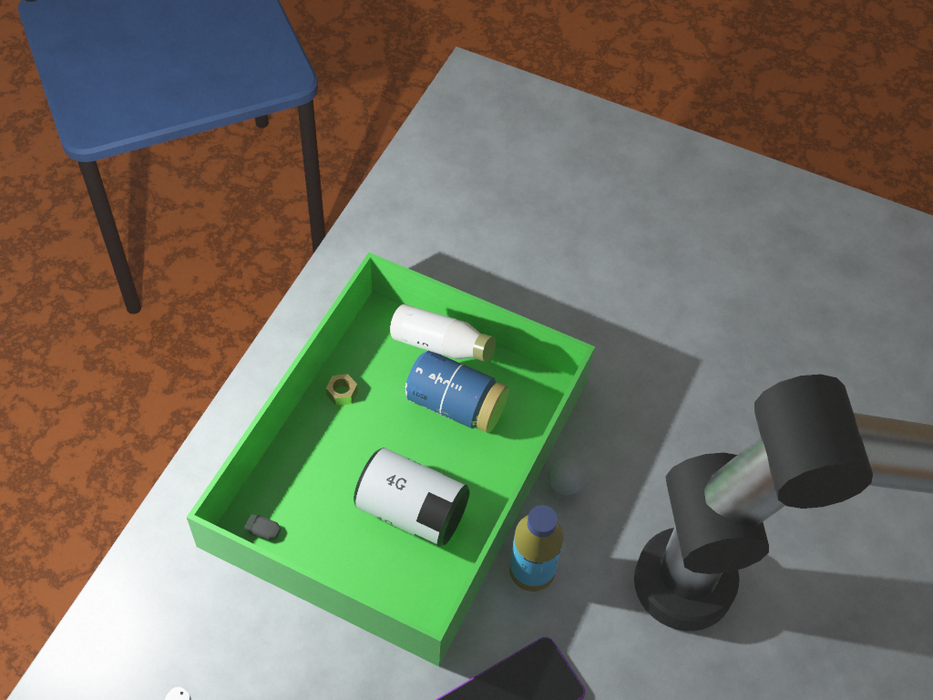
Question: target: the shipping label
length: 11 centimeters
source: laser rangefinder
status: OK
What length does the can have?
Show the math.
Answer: Distance ~ 134.0 cm
Edge pixels: (361, 473), (460, 519)
Apparent span = sqrt((460 - 361)**2 + (519 - 473)**2) = 109 px
Focal length ~ 1230 px
Physical span = distance * apparent span / focal length = 134.0 * 109 / 1230 = 11.9 cm
